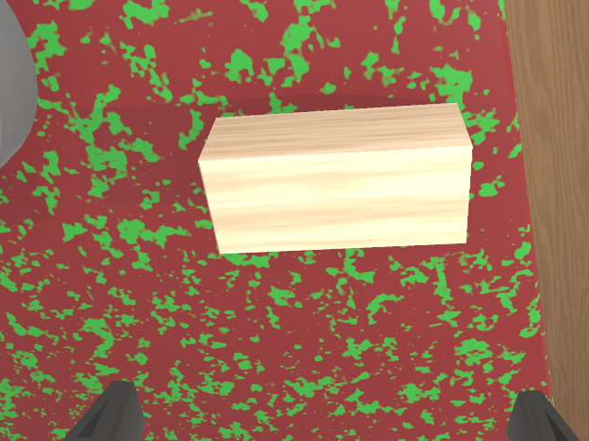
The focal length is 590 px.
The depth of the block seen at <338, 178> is 169 mm.
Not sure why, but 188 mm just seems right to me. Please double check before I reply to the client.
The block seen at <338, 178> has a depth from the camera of 169 mm.
